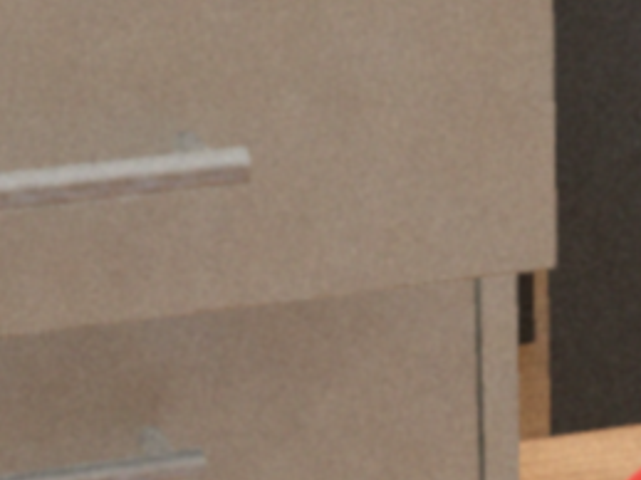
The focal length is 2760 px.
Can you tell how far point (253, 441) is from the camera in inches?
35.8
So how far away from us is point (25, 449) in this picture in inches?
35
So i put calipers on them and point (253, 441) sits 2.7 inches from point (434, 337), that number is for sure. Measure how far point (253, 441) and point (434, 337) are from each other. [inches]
2.7
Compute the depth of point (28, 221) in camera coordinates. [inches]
30.6
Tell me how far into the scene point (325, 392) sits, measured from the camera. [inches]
35.5
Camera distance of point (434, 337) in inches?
35.7
